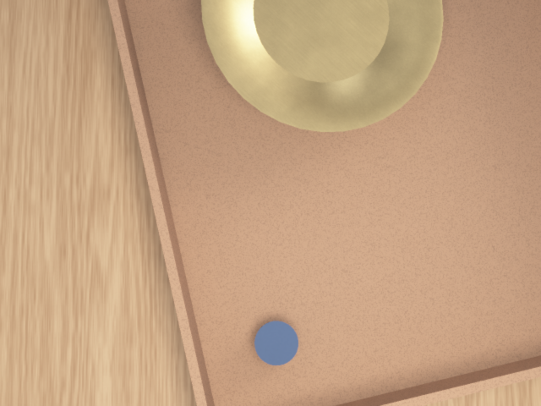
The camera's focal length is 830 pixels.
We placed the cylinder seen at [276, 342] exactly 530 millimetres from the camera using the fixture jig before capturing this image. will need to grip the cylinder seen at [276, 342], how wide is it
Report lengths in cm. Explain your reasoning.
Depth = 53.0 cm (from the question)
Edges: (254, 342), (297, 342)
Size in the image = 297 - 254 = 43 px
True size = depth × size in the image / focal length = 53.0 × 43 / 830 = 2.7 cm
